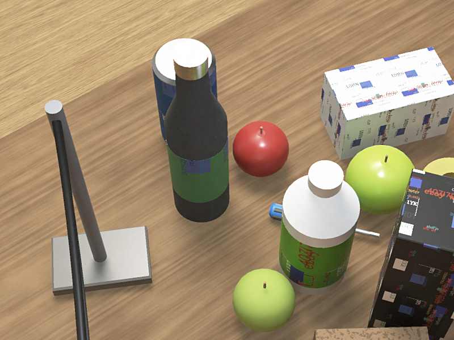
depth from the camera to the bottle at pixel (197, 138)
733 mm
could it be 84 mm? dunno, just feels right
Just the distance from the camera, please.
733 mm
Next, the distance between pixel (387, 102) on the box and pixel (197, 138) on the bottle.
231 mm
